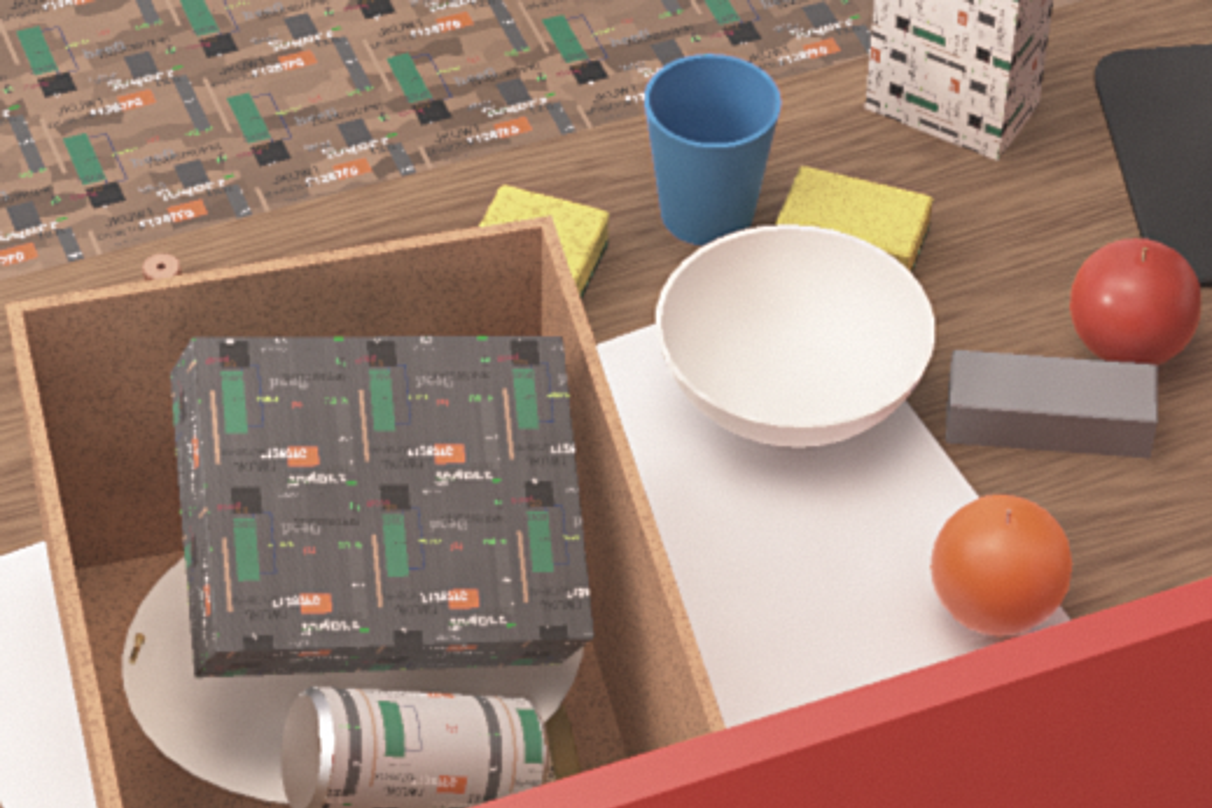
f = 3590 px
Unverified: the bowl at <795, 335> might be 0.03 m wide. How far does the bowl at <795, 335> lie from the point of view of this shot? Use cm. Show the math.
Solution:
True size ≈ 16.6 cm
Edge pixels: (659, 335), (932, 335)
Size in the image = 932 - 659 = 273 px
Depth = focal length · true size / size in the image = 3590 · 16.6 / 273 = 218.3 cm
